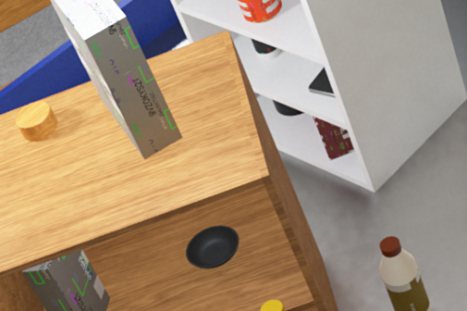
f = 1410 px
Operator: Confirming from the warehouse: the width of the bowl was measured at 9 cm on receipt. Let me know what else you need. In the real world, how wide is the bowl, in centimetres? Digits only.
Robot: 9
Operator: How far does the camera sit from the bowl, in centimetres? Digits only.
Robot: 230
